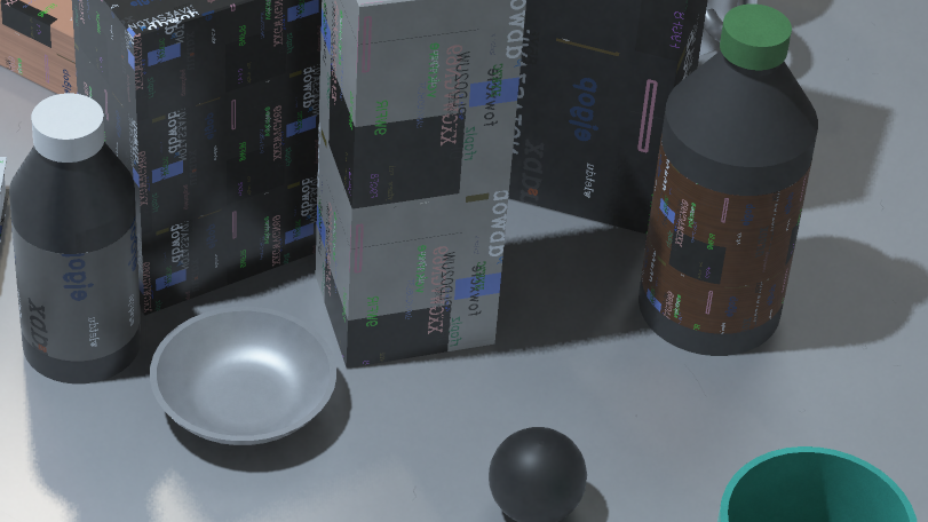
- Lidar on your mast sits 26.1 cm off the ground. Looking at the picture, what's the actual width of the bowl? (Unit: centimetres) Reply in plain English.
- Measured across, the bowl comes to 8.2 cm.
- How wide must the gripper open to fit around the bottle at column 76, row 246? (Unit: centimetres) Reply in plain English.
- The bottle at column 76, row 246 measures 5.2 cm across.
